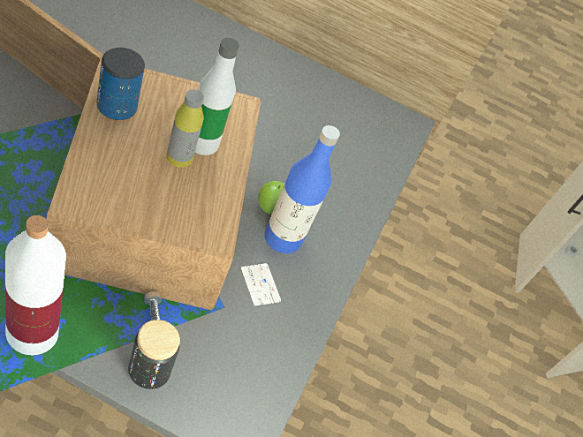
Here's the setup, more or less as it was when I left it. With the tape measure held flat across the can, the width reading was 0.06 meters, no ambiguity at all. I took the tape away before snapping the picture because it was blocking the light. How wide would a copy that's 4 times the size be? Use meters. That would be 0.24 meters.
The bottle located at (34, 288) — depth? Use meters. That's 1.07 meters.
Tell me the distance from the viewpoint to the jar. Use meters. The camera is 1.14 meters from the jar.
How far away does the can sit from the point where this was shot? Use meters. 1.24 meters from the camera.
